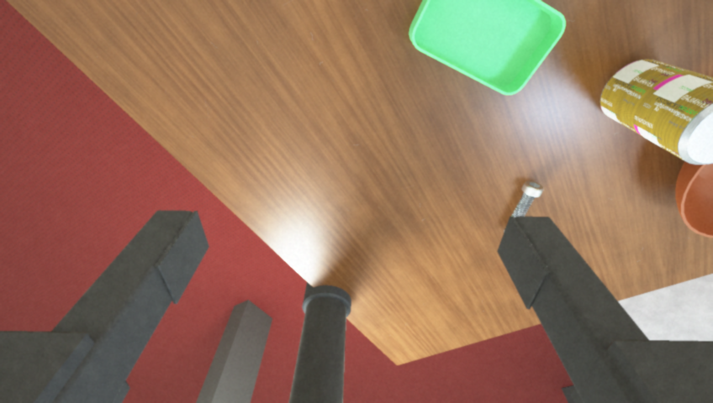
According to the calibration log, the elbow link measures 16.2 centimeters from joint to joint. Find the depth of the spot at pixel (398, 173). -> around 43.6 centimeters
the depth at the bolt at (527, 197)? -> around 43.3 centimeters
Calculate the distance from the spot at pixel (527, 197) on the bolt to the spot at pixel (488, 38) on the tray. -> around 21.5 centimeters
